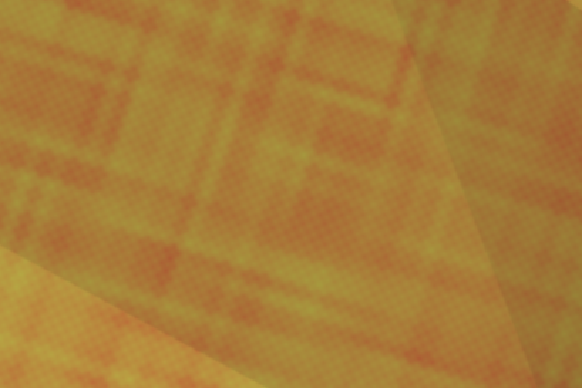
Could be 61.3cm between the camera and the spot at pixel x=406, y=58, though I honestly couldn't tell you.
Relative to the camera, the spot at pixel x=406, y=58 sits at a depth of 53.2cm.
